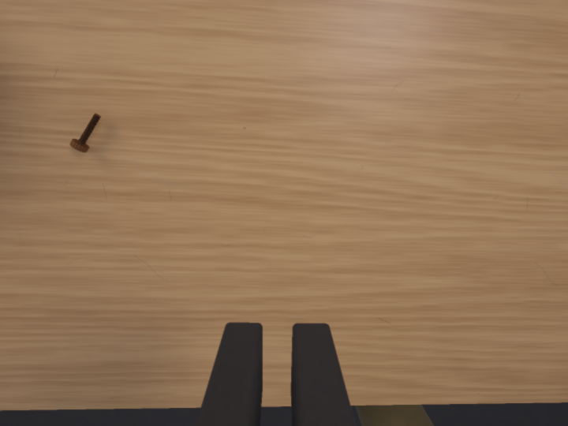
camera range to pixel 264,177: 26 centimetres
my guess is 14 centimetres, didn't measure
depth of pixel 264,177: 26 centimetres
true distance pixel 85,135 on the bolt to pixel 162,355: 20 centimetres
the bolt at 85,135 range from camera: 23 centimetres
